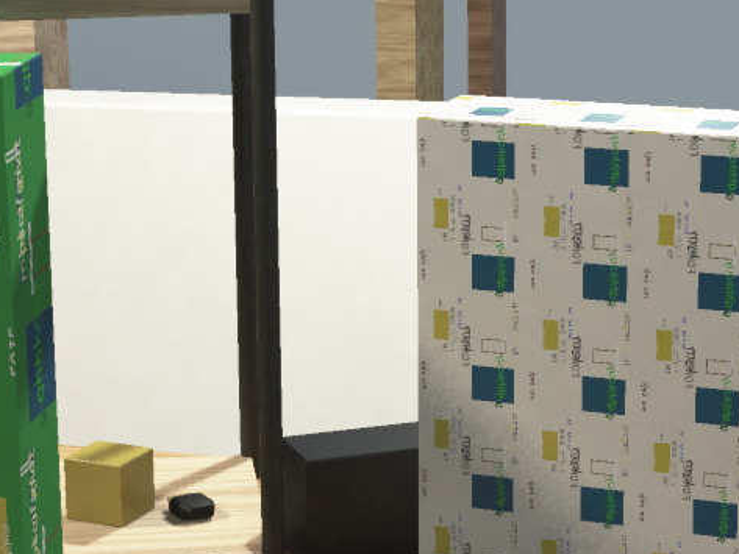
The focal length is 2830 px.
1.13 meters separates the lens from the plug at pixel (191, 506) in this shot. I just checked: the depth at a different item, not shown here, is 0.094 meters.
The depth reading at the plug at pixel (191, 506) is 1.13 meters.
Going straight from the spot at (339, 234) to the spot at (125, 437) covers 0.22 meters.
